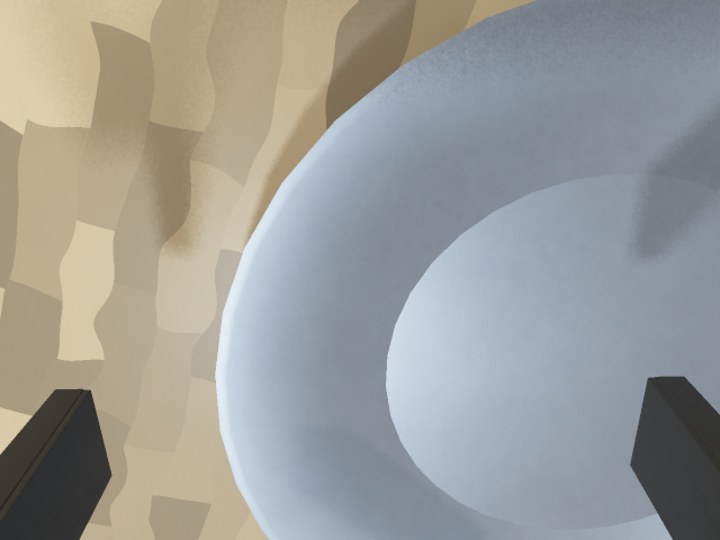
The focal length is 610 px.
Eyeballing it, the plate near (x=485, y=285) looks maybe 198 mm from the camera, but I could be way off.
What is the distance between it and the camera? Depth: 163 mm.
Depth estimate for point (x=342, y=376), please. About 169 mm from the camera.
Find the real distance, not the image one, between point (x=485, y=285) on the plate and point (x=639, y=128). 53 mm
